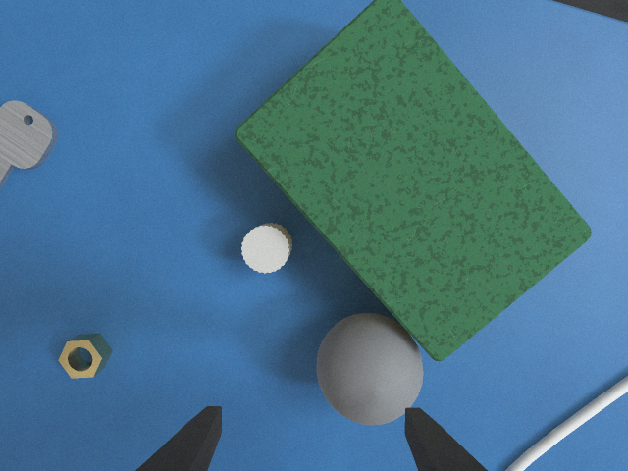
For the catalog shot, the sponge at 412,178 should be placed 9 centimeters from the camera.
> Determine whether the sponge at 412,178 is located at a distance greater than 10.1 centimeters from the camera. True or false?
True.
